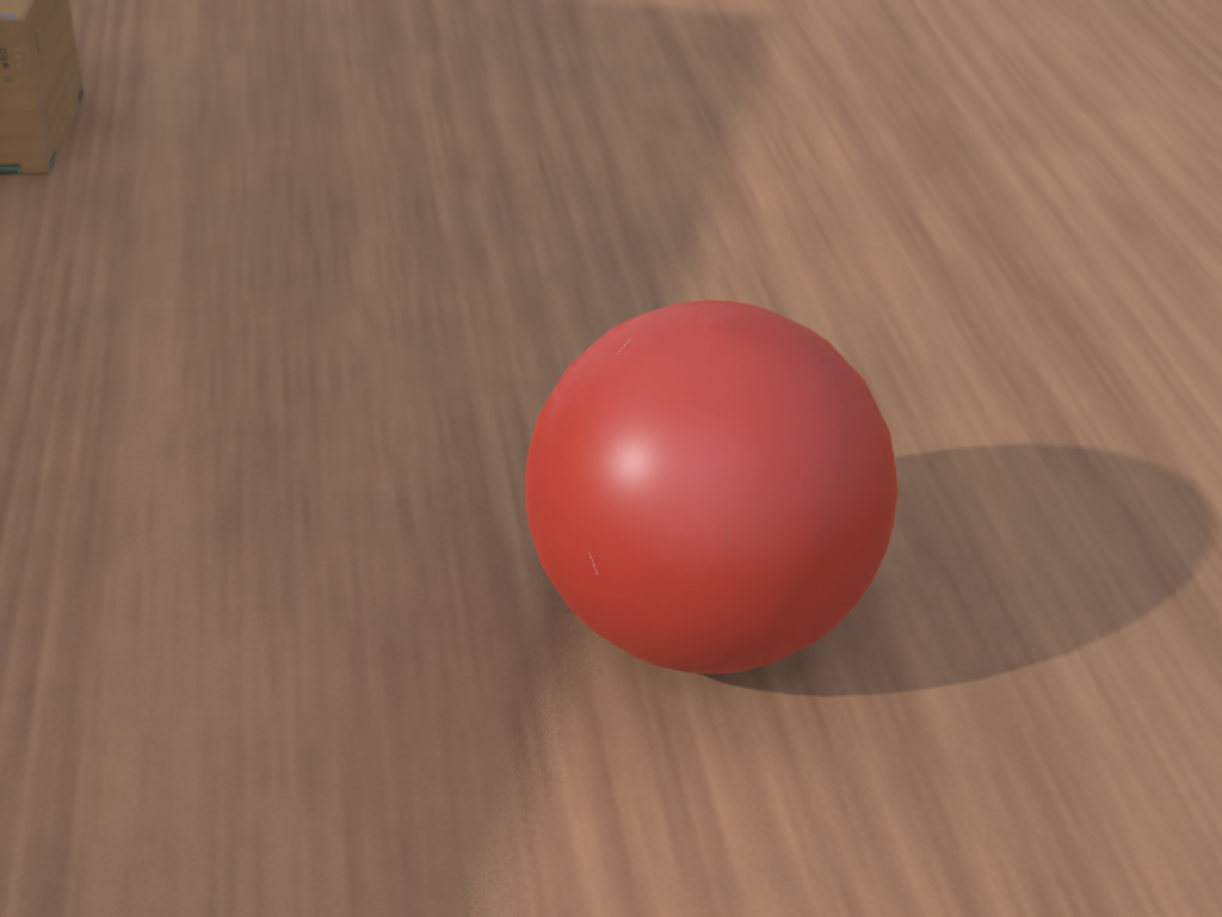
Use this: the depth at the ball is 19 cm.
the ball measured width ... 4 cm
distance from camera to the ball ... 19 cm
